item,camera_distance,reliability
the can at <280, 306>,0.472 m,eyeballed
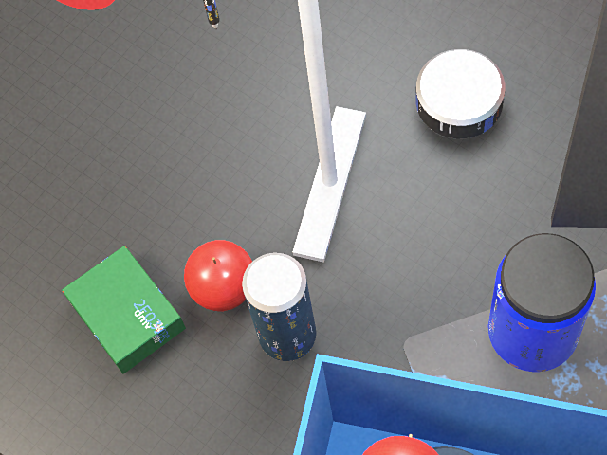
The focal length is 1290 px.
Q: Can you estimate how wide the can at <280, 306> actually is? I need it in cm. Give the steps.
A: Distance from the camera ≈ 107.1 cm
Edges: (251, 315), (309, 298)
Size in the image = √((309 − 251)² + (315 − 298)²) = 60 px
Actual size = distance from the camera × size in the image ÷ focal length = 107.1 × 60 ÷ 1290 = 5.0 cm
